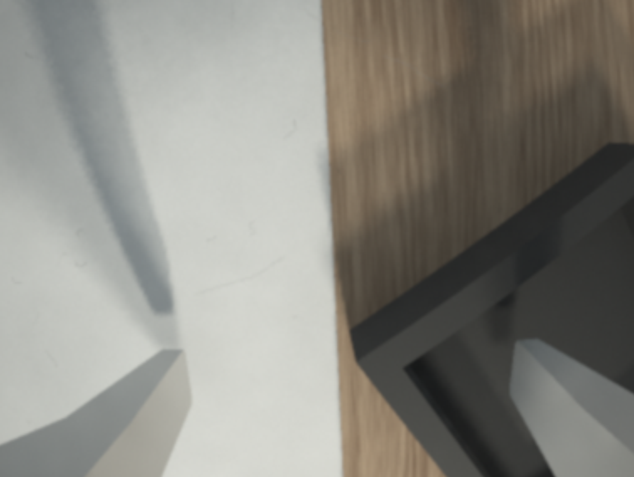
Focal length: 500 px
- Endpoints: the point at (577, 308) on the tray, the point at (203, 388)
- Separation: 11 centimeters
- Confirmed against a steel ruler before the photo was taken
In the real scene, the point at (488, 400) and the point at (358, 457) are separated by 4.2 centimeters, point to point.
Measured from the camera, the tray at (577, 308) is 13.1 centimeters away.
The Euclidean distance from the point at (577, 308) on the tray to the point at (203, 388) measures 11 centimeters.
